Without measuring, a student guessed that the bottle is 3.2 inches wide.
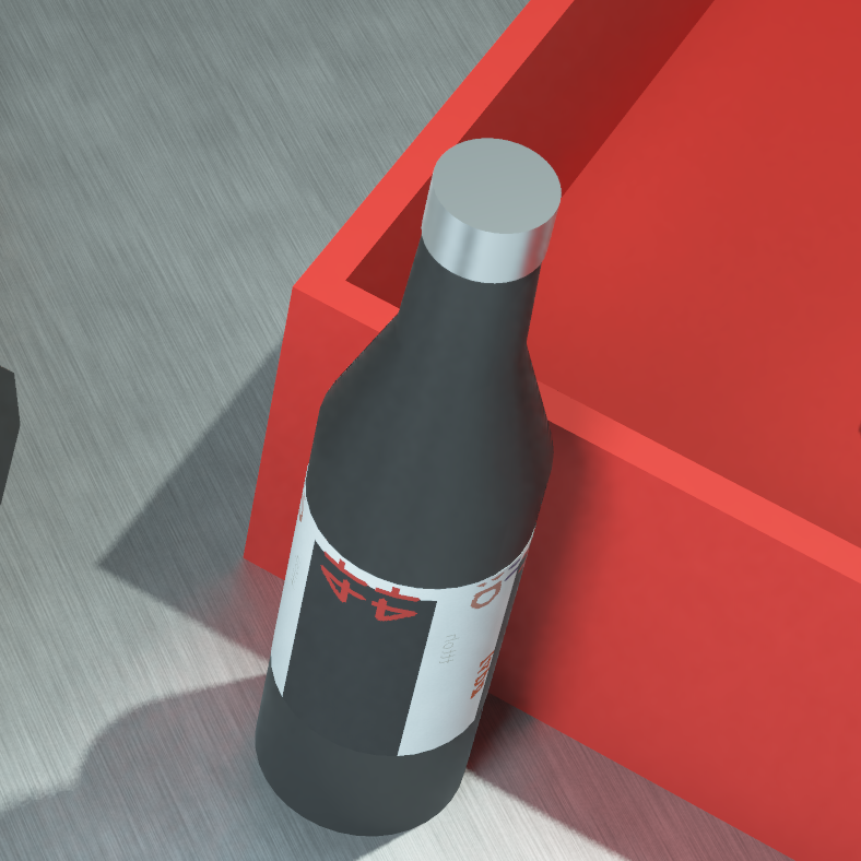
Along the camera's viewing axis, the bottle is 33.6 inches out.
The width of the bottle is 2.3 inches.
